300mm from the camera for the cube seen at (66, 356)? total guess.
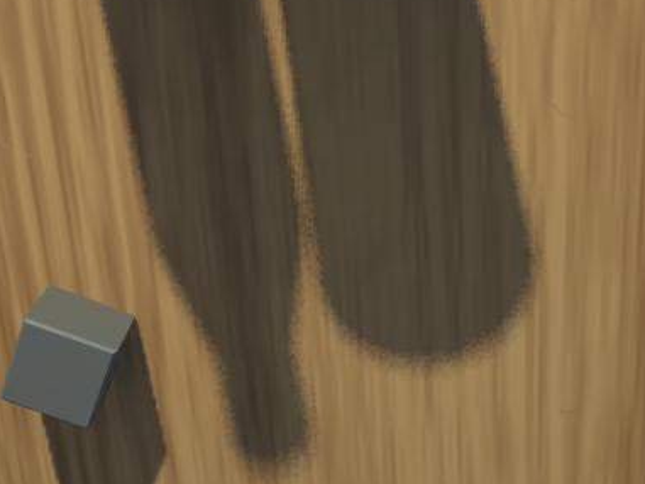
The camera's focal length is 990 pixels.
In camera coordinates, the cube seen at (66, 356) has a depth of 359mm.
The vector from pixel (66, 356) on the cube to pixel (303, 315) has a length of 92mm.
